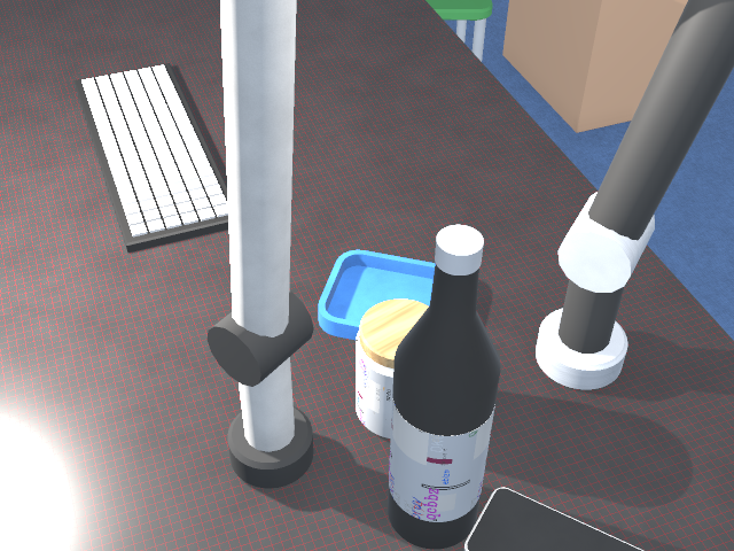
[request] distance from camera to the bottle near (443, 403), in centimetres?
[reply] I'd estimate 65.2 centimeters.
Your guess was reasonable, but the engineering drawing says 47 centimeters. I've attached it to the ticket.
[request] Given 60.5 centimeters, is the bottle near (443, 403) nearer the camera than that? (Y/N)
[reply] Y.
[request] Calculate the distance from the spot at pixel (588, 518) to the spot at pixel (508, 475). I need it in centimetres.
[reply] Straight line: 5.5 centimeters.
